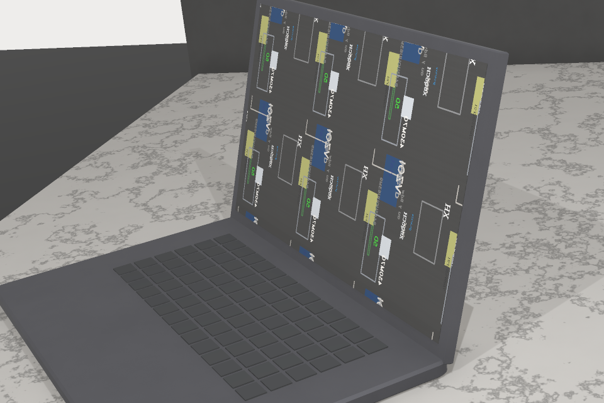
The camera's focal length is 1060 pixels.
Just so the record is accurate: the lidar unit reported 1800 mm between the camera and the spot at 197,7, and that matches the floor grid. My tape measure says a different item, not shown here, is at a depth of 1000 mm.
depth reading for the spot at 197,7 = 1800 mm
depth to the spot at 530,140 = 1339 mm
